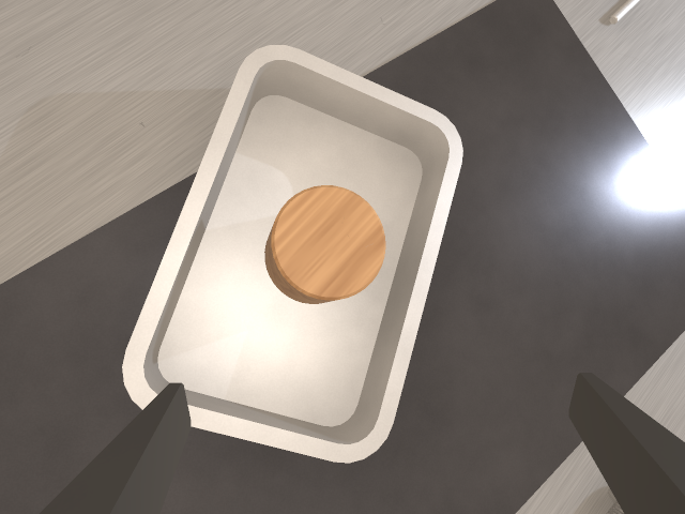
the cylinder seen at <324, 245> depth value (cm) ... 19.1
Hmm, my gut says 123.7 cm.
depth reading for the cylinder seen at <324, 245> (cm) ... 19.1
